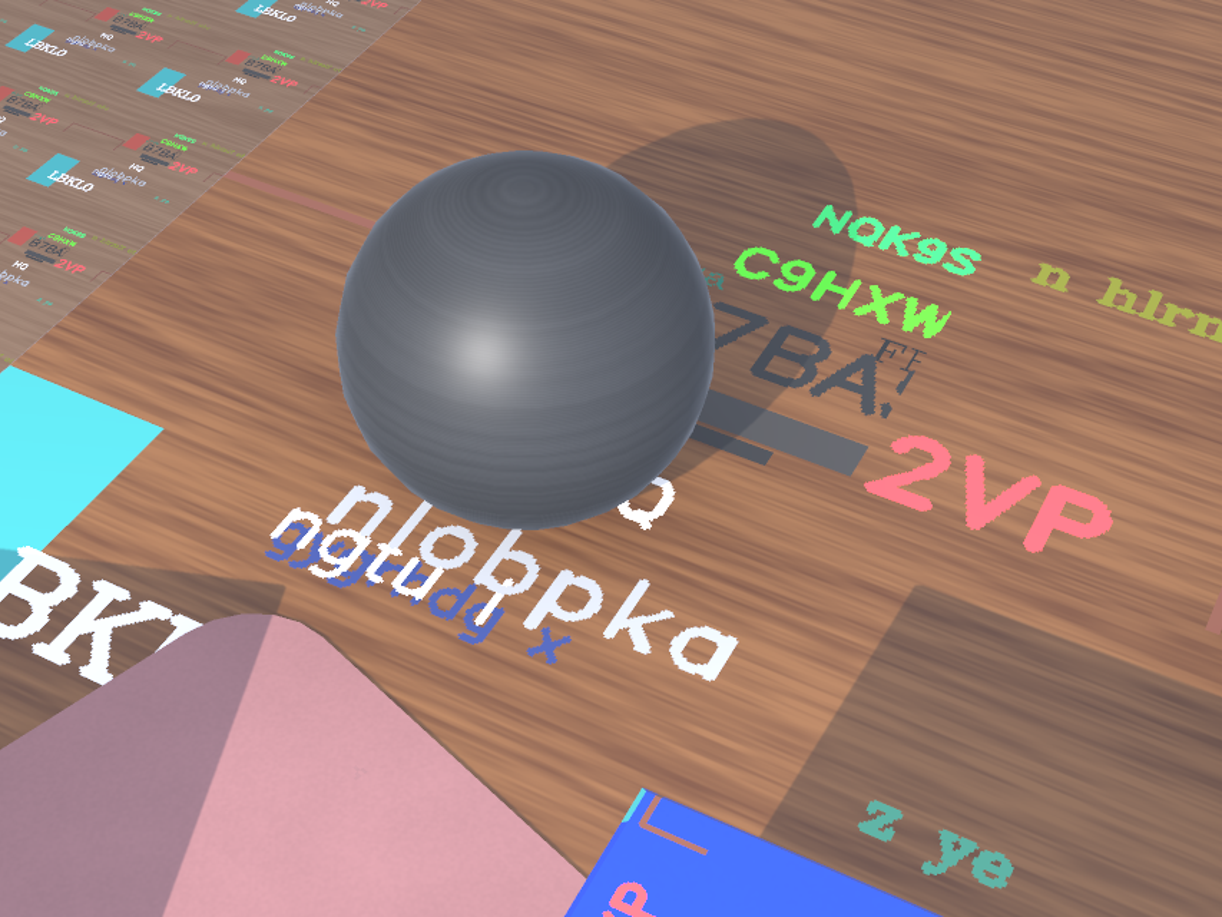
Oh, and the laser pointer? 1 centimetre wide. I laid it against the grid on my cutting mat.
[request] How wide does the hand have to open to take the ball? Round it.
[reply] 5 centimetres
